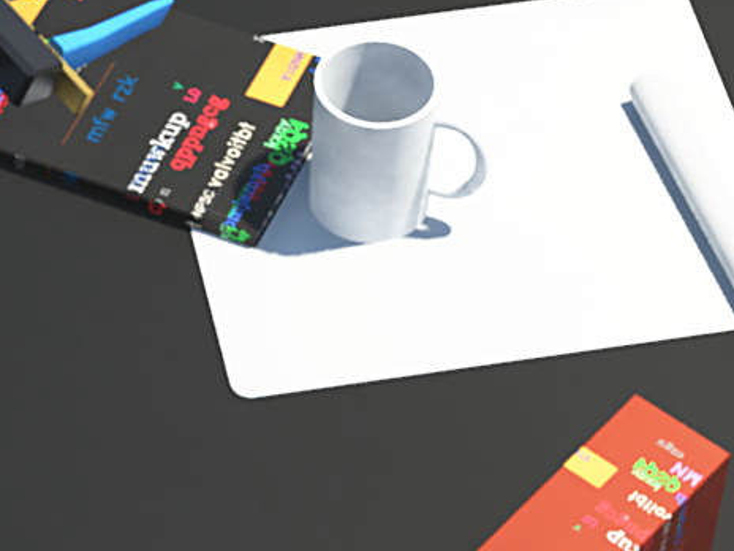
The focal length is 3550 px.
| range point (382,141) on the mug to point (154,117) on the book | 0.19 metres |
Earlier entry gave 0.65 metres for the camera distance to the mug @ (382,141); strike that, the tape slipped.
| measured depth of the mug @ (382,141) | 2.15 metres |
